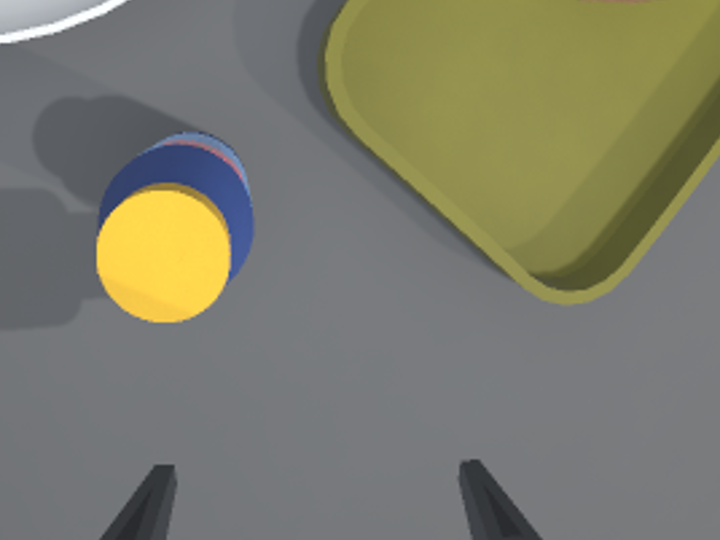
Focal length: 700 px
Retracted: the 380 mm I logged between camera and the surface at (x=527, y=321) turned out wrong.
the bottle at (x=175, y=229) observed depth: 148 mm
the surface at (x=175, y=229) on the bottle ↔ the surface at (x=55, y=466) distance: 192 mm
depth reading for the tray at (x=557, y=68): 278 mm
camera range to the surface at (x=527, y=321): 307 mm
